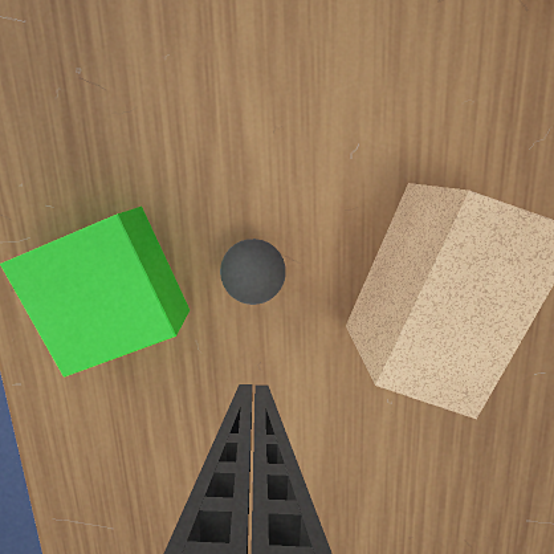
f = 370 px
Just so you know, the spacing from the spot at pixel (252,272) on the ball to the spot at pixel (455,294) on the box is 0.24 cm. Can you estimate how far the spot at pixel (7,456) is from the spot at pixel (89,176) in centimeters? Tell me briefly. 139.8 cm or so.
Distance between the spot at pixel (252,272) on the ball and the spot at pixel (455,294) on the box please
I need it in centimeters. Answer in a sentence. It looks closer to 9.9 cm, so I'd double-check that 0.24 cm.
